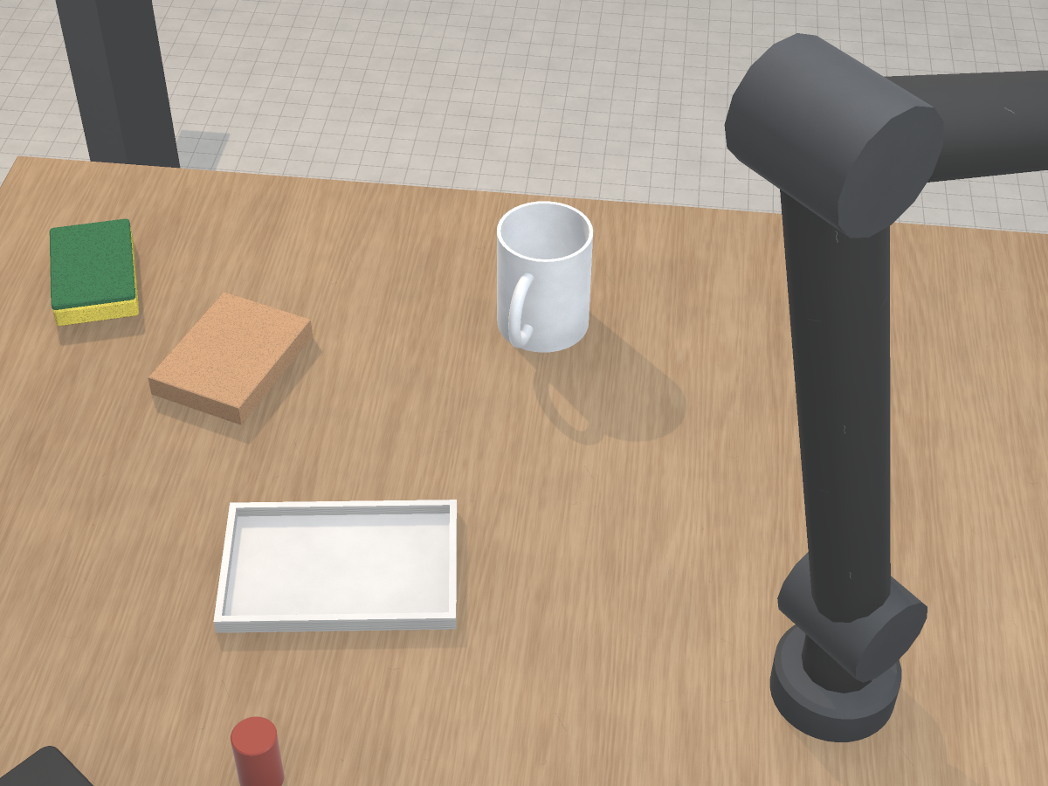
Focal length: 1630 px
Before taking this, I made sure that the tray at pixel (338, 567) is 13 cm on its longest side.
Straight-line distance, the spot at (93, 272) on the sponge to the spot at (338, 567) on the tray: 29 cm.
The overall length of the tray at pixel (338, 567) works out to 13 cm.
